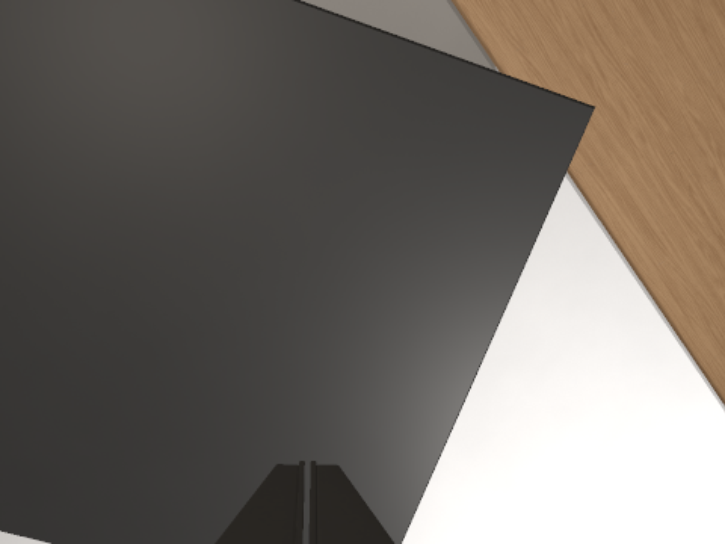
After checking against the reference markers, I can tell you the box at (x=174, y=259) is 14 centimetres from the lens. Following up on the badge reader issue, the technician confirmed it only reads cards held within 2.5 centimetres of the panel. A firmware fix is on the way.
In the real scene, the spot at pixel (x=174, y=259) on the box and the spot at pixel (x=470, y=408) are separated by 13.7 centimetres, point to point.
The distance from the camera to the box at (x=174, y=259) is 14 centimetres.
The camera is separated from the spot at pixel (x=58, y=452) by 15.3 centimetres.
